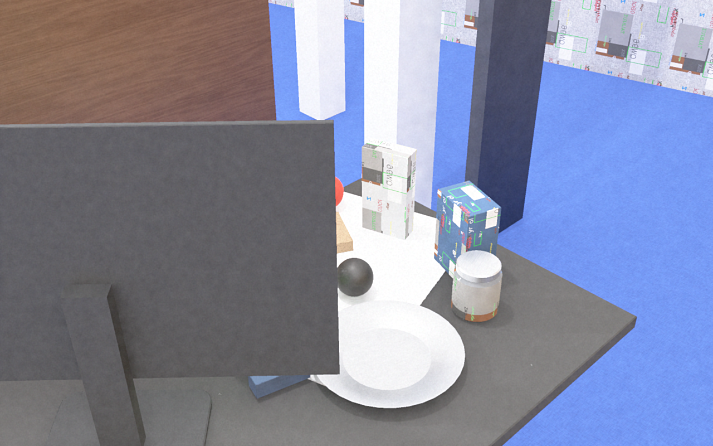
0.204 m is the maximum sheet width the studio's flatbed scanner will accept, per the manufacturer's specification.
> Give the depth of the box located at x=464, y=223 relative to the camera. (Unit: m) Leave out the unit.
1.326
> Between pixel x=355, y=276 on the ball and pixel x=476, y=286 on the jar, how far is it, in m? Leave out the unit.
0.202
